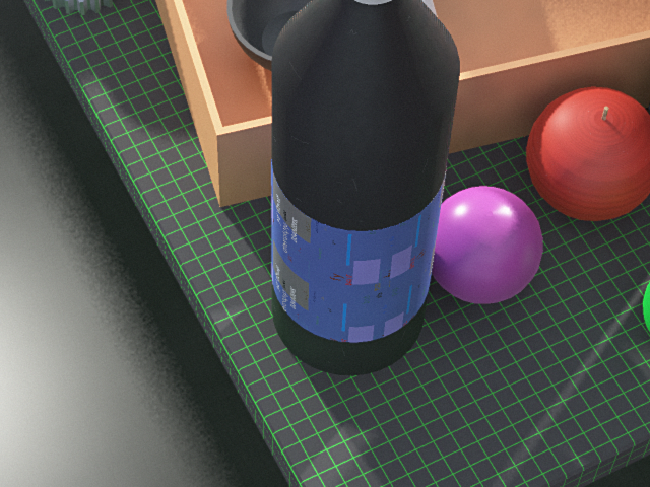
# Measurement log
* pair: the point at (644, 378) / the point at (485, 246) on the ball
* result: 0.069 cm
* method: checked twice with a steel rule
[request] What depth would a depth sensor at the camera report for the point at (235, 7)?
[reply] About 112.4 cm
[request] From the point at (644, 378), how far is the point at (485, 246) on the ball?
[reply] 0.069 cm can't be right. It looks like about 12.2 cm.
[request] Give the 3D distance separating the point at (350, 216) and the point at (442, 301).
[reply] About 18.5 cm
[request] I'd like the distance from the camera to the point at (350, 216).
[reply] About 88.6 cm
